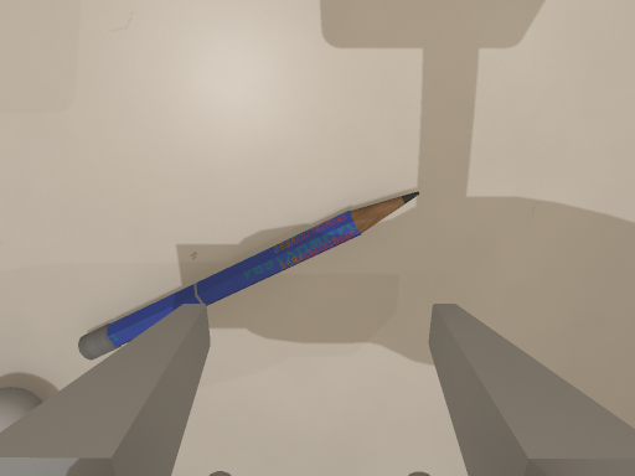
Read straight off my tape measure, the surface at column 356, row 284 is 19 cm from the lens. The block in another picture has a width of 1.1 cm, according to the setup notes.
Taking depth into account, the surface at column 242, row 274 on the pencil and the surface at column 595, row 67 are 14.9 cm apart.
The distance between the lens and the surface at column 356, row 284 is 19 cm.
